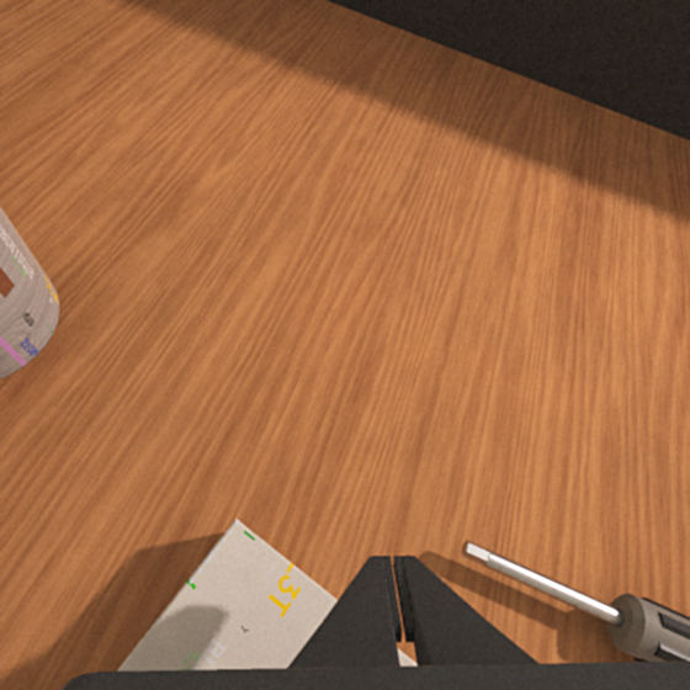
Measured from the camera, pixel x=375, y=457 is 21.8 cm away.
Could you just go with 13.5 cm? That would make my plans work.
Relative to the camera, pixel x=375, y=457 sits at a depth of 21.8 cm.
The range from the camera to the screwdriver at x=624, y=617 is 18.7 cm.
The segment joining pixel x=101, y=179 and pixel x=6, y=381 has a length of 13.5 cm.
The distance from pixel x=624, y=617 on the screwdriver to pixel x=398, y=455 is 11.3 cm.
